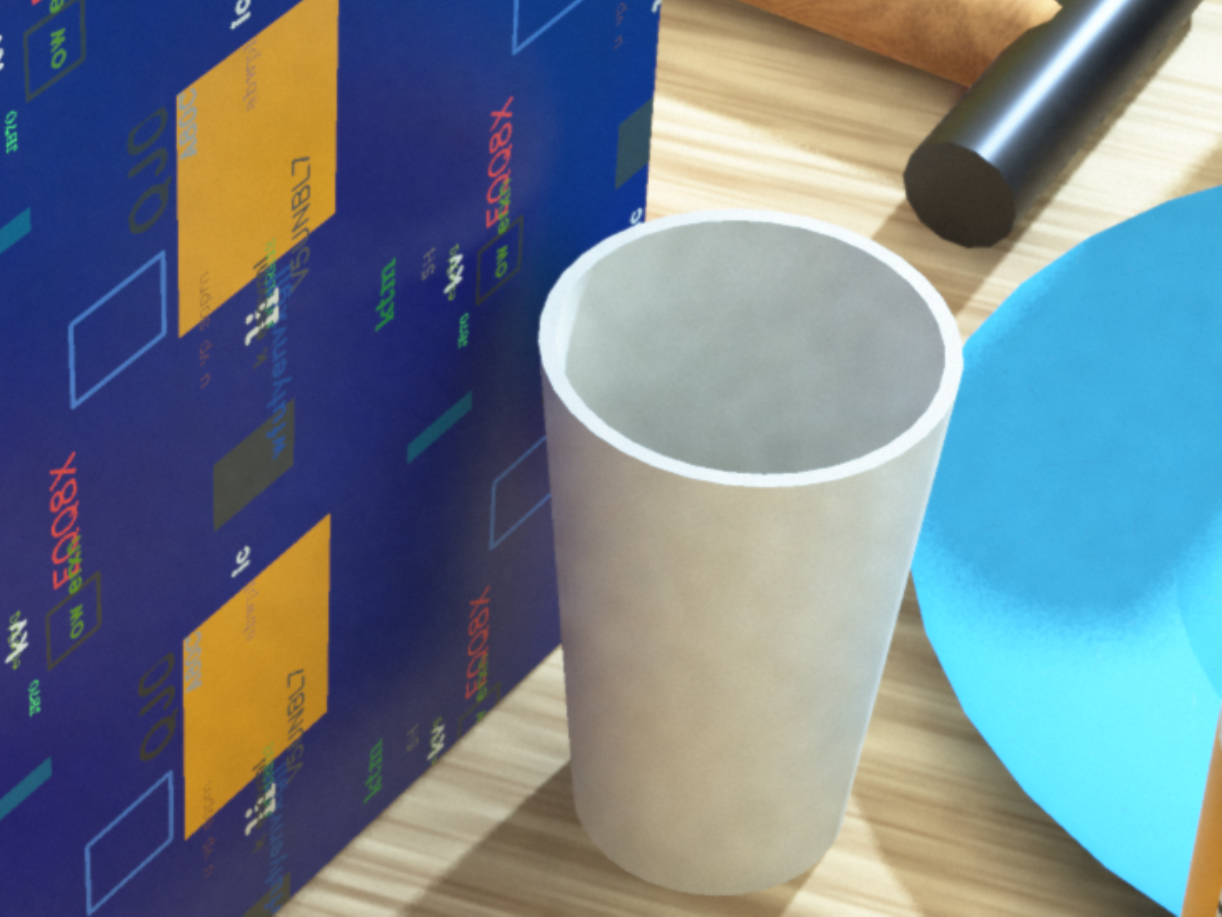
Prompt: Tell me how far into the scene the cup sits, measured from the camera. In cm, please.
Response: 80.5

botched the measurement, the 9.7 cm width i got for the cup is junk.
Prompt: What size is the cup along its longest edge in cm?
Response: 12.6

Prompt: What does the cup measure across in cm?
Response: 6.4

